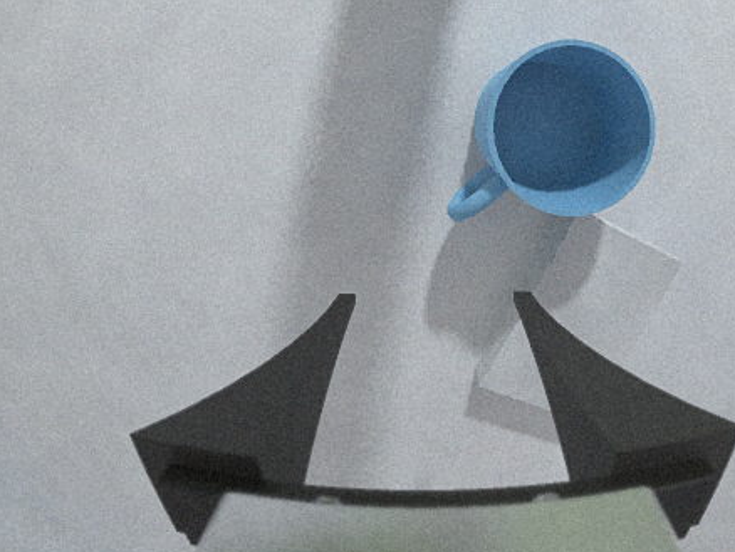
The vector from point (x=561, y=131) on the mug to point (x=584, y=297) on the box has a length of 11.1 cm.
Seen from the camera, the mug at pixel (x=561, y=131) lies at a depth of 26.1 cm.
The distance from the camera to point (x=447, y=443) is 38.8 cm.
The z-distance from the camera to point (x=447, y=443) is 38.8 cm.
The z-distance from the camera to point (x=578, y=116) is 27.1 cm.
